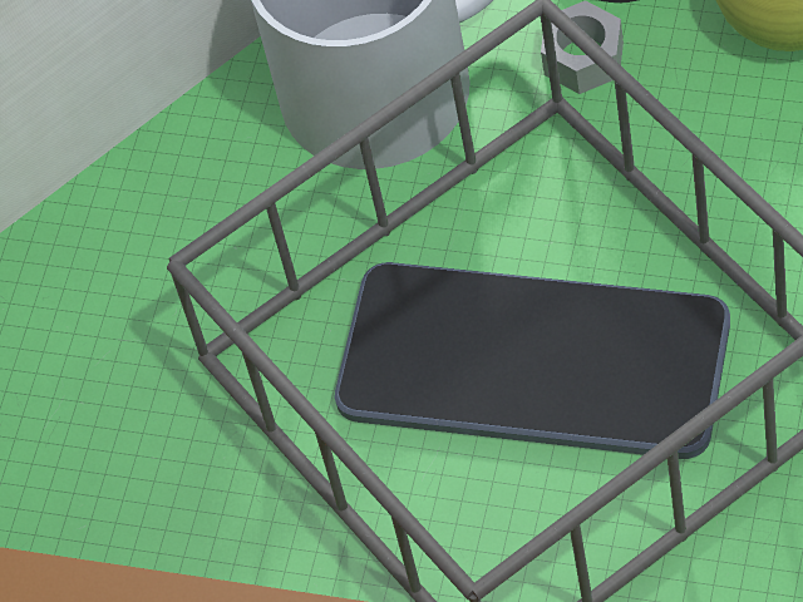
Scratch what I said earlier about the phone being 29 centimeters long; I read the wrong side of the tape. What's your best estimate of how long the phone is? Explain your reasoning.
Depth ~ 127.5 cm
Opposite edges: (347, 337), (720, 379)
Span in pixels = sqrt((720 - 347)**2 + (379 - 337)**2) = 375 px
Focal length ~ 3200 px
Actual span = depth * span in pixels / focal length = 127.5 * 375 / 3200 = 14.9 cm
